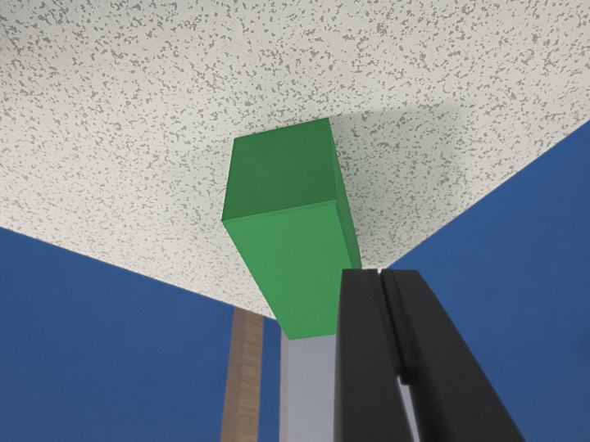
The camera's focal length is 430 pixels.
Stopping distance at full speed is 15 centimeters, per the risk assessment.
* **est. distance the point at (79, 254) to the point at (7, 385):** 136 centimeters
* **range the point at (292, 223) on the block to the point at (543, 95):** 15 centimeters
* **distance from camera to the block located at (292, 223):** 20 centimeters
